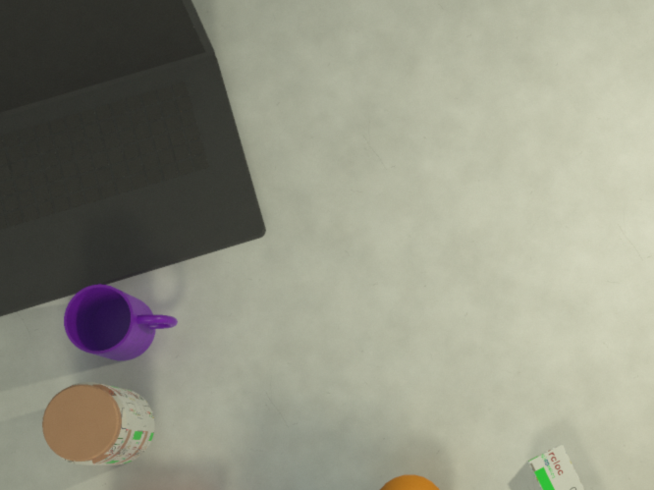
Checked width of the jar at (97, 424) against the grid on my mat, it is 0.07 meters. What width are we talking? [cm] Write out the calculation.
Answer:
Actual size = 7.0 cm, as given
No estimate is needed, so the answer is 7.0 cm.
